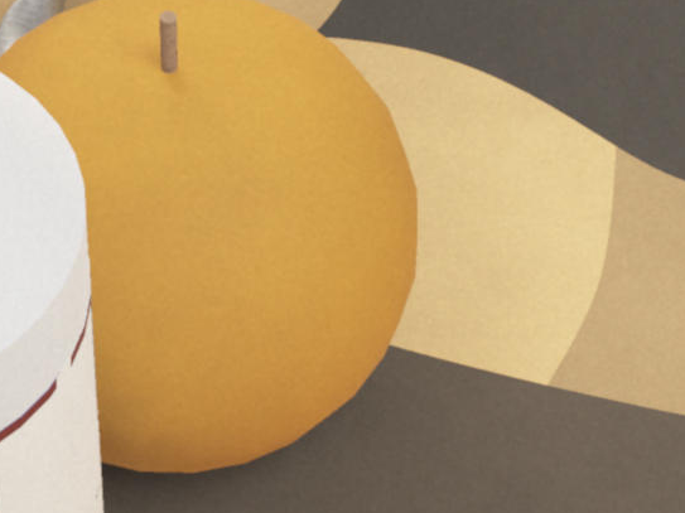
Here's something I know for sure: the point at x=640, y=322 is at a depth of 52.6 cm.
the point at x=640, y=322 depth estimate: 52.6 cm
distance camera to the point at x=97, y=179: 45.6 cm
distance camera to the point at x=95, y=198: 45.6 cm
